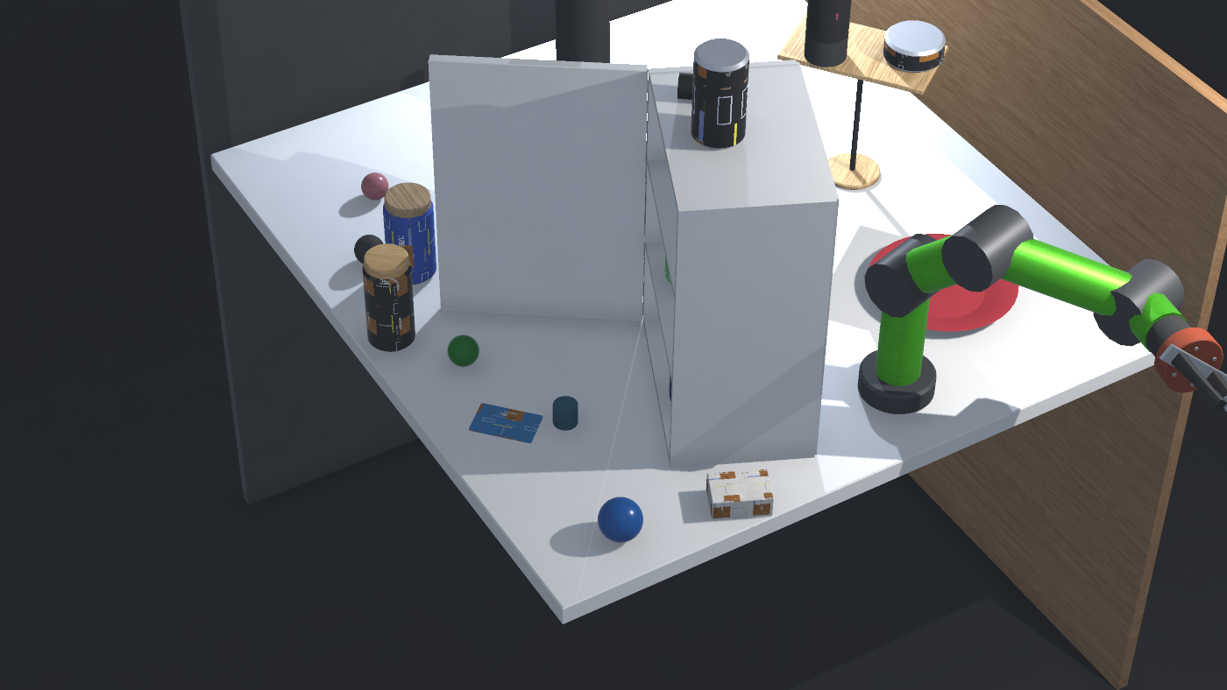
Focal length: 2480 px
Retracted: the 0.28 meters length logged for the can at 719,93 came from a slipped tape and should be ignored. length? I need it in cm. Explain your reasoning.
Distance ≈ 295.9 cm
Edge pixels: (718, 149), (722, 39)
Span in the image = sqrt((722 - 718)^2 + (149 - 39)^2) = 110 px
Real span = distance * span in the image / focal length = 295.9 * 110 / 2480 = 13.1 cm
